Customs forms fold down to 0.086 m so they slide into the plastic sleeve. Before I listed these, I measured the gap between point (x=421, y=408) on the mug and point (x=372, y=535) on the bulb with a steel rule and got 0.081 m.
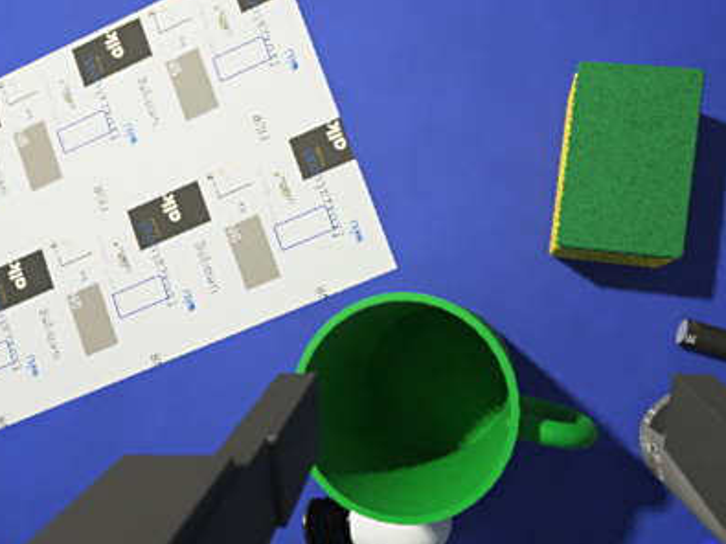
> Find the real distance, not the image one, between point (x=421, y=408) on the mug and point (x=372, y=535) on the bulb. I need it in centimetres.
Straight line: 8.1 cm.
